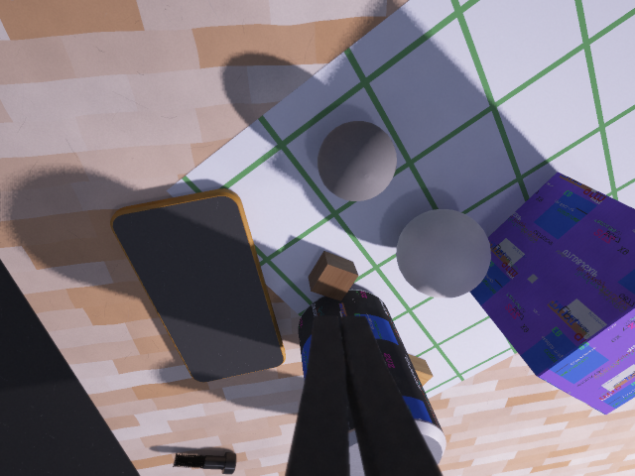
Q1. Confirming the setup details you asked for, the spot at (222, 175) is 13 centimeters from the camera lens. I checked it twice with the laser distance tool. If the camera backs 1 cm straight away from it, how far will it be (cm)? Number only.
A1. 14

